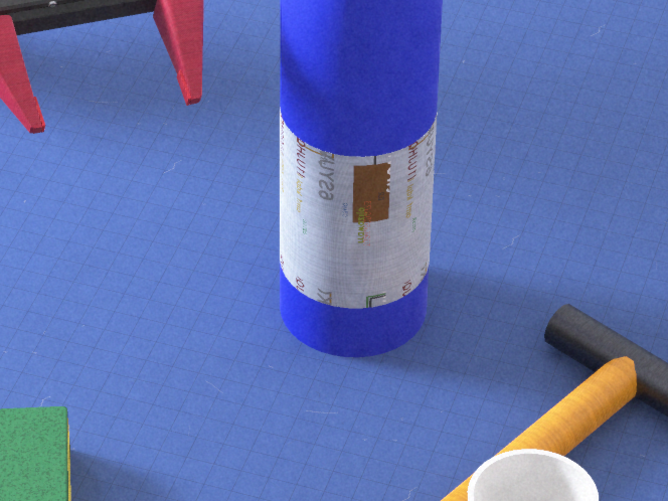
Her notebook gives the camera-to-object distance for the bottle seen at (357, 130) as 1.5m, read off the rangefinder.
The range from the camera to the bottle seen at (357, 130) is 1.5m.
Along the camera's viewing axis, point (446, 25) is 1.85m out.
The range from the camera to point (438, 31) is 1.49m.
